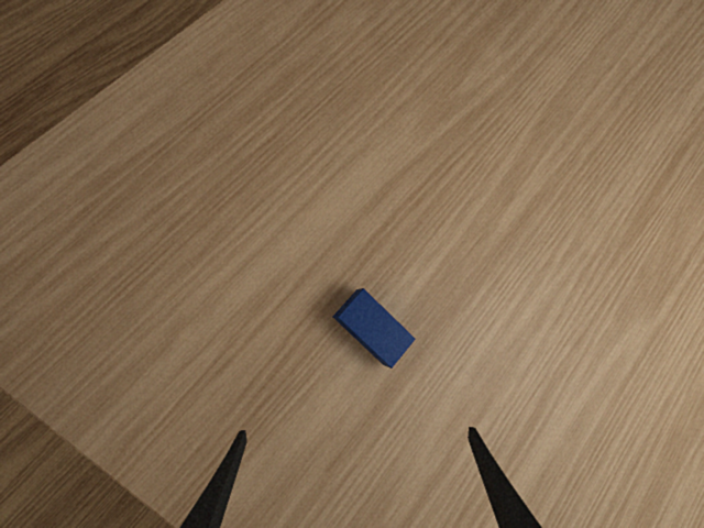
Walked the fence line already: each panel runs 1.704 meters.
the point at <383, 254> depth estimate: 0.327 meters
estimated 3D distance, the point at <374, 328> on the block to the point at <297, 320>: 0.061 meters
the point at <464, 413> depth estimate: 0.328 meters
